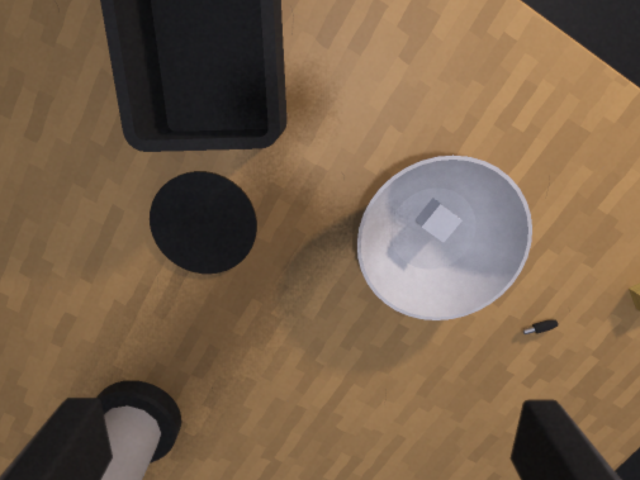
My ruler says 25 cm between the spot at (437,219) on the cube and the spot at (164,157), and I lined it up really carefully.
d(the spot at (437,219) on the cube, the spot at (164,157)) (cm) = 25
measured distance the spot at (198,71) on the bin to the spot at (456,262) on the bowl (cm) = 29
